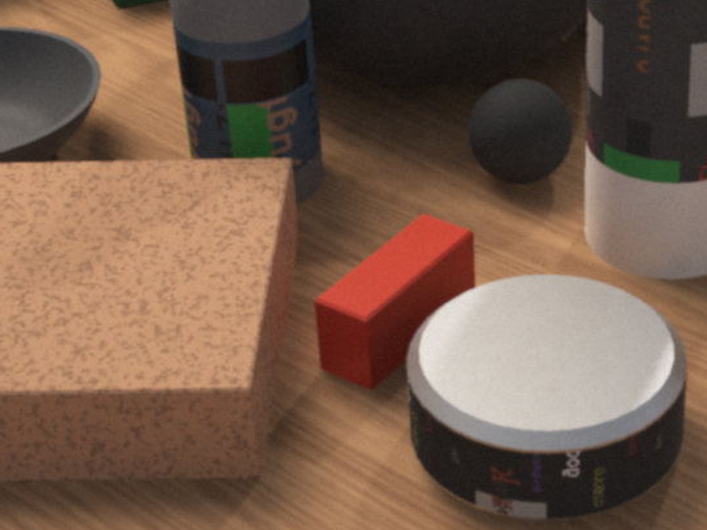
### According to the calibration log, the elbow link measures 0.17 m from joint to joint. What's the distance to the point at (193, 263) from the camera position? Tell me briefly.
Along the camera's viewing axis, the point at (193, 263) is 0.574 m out.

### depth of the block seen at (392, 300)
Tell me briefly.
The block seen at (392, 300) is at a depth of 0.561 m.

